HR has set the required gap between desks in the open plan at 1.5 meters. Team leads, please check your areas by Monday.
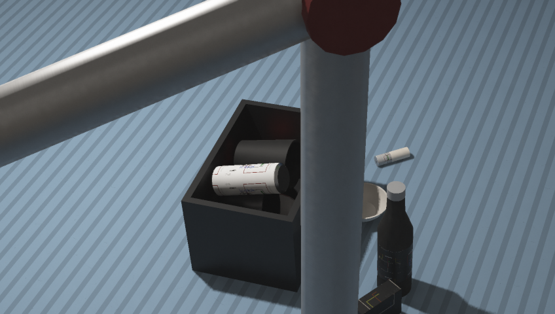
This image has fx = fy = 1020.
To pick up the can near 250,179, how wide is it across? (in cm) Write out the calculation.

Distance ~ 177.7 cm
Edge pixels: (249, 164), (250, 194)
Size in pixels = sqrt((250 - 249)**2 + (194 - 164)**2) = 30 px
True size = distance * size in pixels / focal length = 177.7 * 30 / 1020 = 5.2 cm
